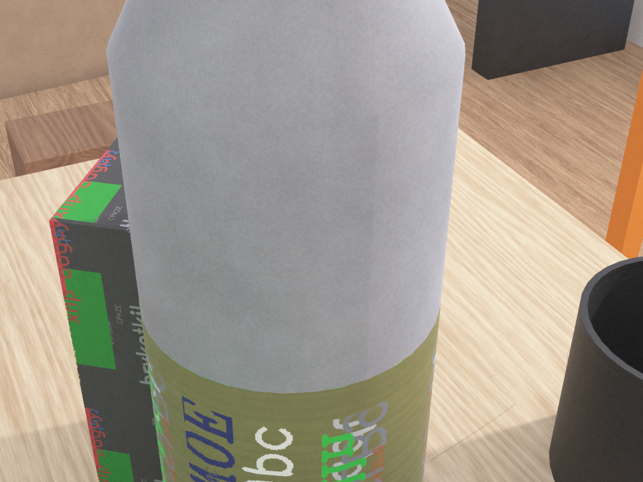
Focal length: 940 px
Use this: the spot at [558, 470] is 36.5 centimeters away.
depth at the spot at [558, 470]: 36.5 centimeters
